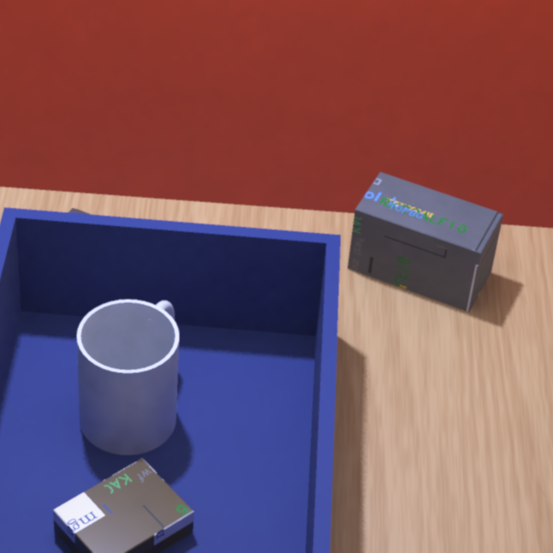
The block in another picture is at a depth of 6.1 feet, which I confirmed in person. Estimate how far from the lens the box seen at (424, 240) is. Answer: 5 feet
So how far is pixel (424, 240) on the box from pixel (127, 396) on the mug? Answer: 1.1 feet
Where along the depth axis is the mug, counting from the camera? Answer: 4.5 feet
